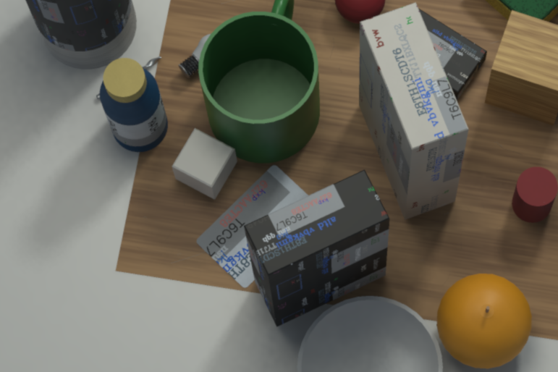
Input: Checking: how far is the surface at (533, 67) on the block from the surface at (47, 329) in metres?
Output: 0.41
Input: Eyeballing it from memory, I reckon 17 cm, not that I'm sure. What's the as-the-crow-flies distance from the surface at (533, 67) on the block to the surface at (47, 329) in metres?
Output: 0.41
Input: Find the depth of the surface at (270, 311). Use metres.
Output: 1.44
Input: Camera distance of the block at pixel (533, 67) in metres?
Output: 1.41
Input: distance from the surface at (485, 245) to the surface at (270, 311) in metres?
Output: 0.17
